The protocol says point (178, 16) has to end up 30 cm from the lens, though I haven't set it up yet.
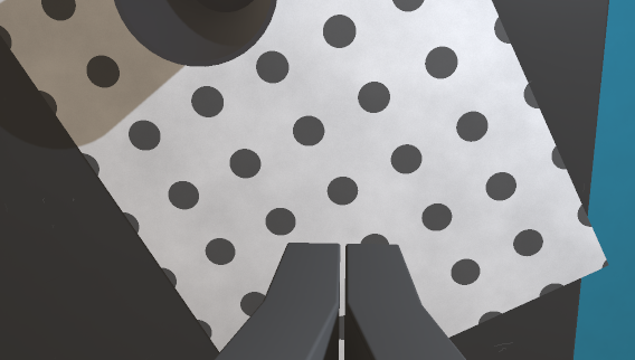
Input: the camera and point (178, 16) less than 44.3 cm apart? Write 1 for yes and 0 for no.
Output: 1
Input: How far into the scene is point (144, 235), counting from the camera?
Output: 49 cm.
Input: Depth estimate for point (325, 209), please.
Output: 48.2 cm.
